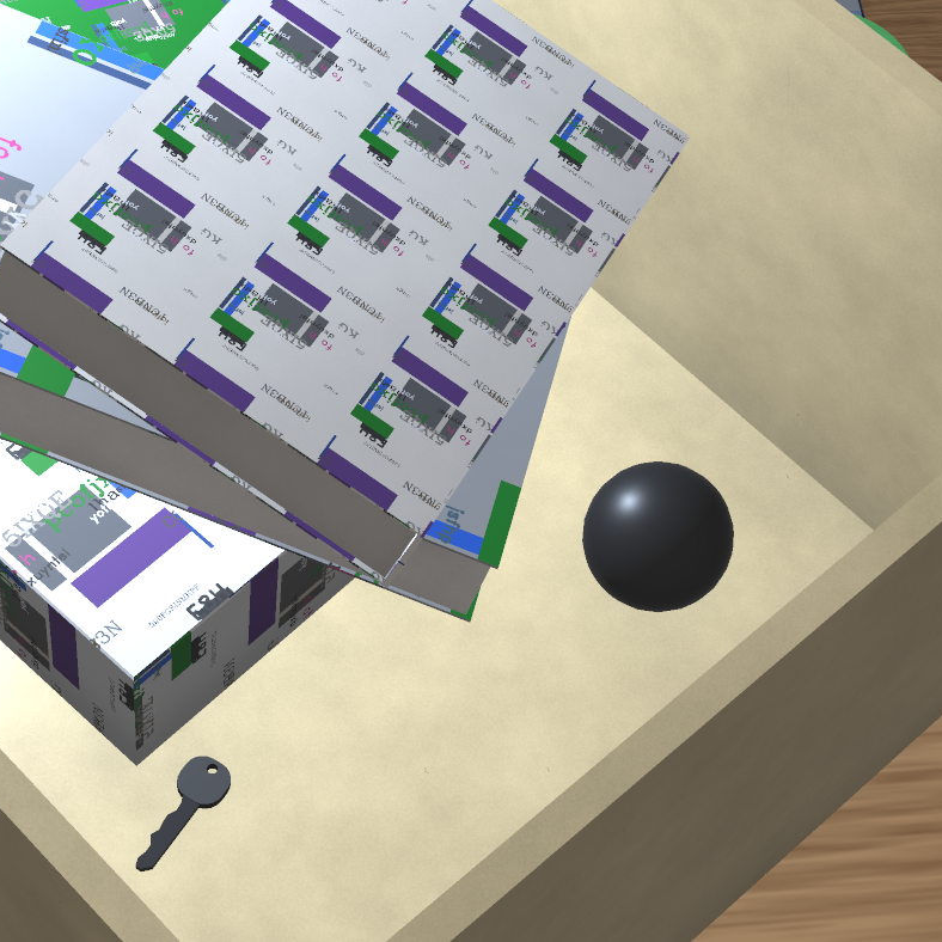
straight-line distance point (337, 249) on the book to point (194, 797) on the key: 23.1 centimeters
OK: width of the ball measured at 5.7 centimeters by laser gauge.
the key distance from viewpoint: 98 centimeters
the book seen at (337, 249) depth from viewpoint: 85.4 centimeters
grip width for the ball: 5.7 centimeters
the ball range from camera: 99.8 centimeters
